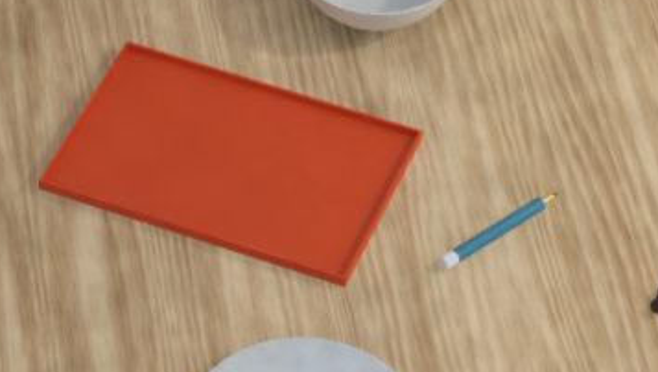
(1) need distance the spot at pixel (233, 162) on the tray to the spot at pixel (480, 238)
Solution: about 0.24m
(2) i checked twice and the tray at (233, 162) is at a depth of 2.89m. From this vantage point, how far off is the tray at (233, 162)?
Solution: 2.89m
